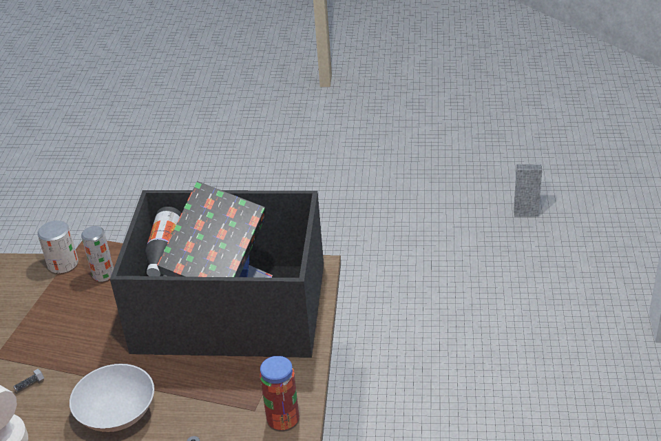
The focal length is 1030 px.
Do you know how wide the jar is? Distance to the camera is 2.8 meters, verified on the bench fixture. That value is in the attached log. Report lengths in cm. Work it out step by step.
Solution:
Distance = 280.0 cm (as stated)
Edge pixels: (263, 395), (296, 390)
Size in the image = √((296 - 263)² + (395 - 390)²) = 33 px
Physical size = distance × size in the image / focal length = 280.0 × 33 / 1030 = 9.0 cm
